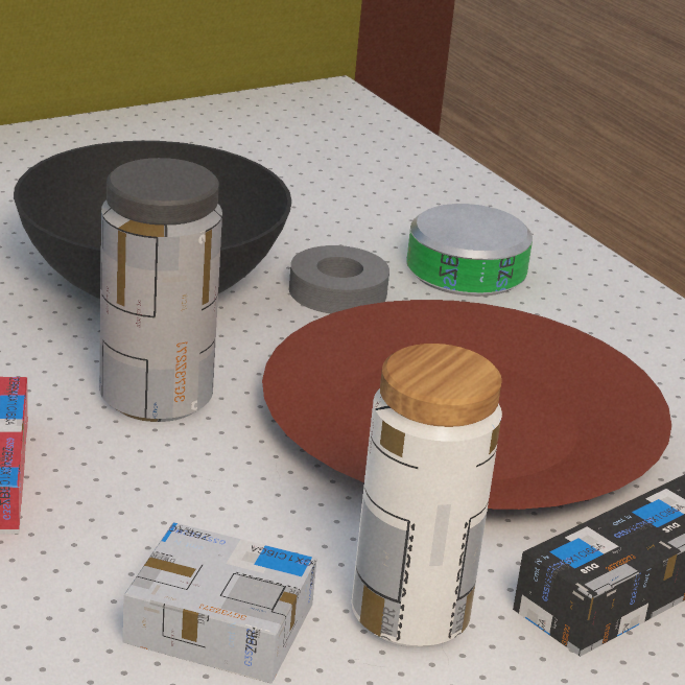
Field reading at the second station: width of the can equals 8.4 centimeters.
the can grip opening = 8.4 centimeters
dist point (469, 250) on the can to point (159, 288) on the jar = 28.8 centimeters
